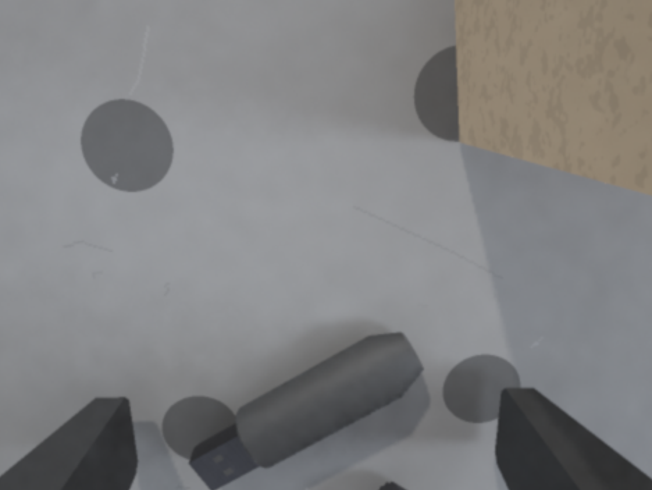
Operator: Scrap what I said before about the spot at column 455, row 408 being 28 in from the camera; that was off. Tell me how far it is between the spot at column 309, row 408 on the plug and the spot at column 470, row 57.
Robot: 2.6 in
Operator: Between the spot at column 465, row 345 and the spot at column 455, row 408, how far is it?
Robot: 0.6 in
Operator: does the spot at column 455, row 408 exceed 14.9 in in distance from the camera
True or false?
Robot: False
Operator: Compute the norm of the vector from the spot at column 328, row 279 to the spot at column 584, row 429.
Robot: 2 in
